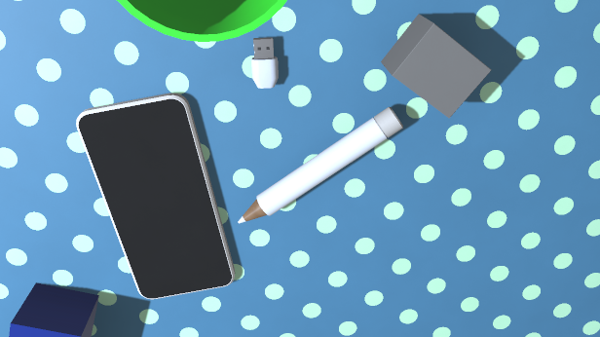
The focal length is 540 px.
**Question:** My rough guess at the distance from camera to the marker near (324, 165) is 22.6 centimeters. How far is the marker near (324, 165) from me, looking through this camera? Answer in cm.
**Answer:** Approximately 35.4 centimeters

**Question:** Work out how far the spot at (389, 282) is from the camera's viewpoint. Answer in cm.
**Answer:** Approximately 41.8 centimeters

